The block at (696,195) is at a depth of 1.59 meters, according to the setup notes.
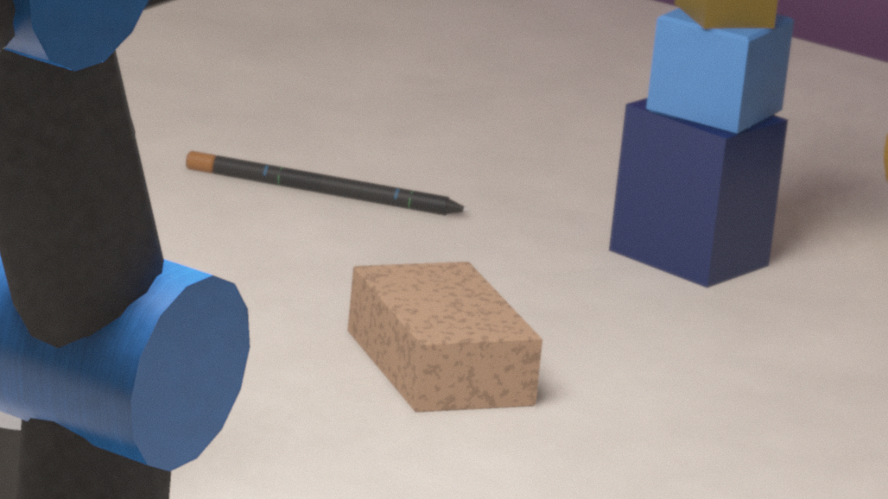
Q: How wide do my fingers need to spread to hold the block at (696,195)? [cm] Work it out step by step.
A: Depth = 159.0 cm, as given
Opposite edges: (616, 184), (776, 206)
Apparent size = √((776 − 616)² + (206 − 184)²) = 162 px
Focal length ≈ 3800 px
Actual size = depth × apparent size / focal length = 159.0 × 162 / 3800 = 6.8 cm
